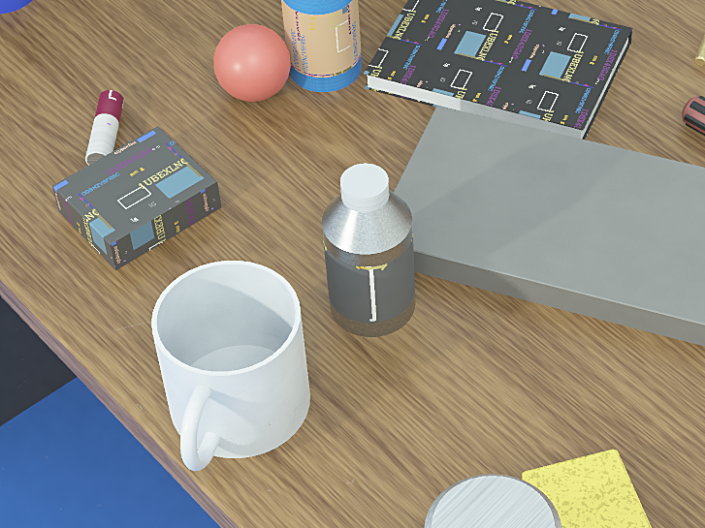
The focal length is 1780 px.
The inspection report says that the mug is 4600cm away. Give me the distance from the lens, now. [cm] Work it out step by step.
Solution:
4600cm can't be right, so I'll go by the picture.
Real size ≈ 8.9 cm
Endpoints: (162, 376), (304, 344)
Size in the image = √((304 − 162)² + (376 − 344)²) = 146 px
Depth = focal length × real size / size in the image = 1780 × 8.9 / 146 = 108.5 cm
